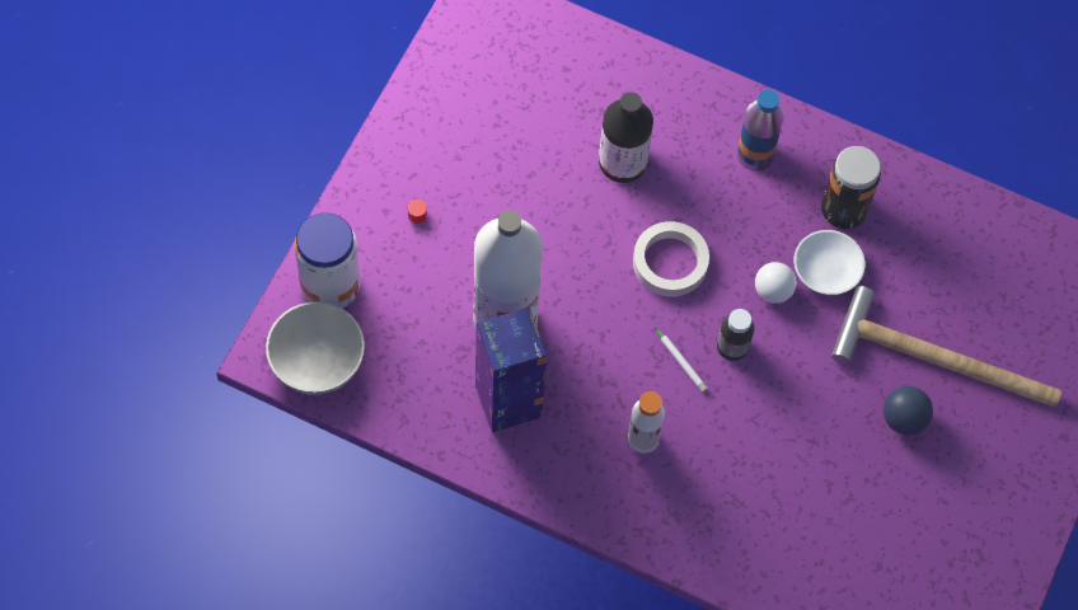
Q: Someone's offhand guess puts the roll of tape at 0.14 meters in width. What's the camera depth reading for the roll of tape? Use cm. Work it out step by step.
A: Physical size ~ 10.4 cm
Opposite edges: (633, 258), (708, 258)
Apparent size = 708 - 633 = 75 px
Focal length ~ 2310 px
Distance from the camera = focal length * physical size / apparent size = 2310 * 10.4 / 75 = 320.3 cm
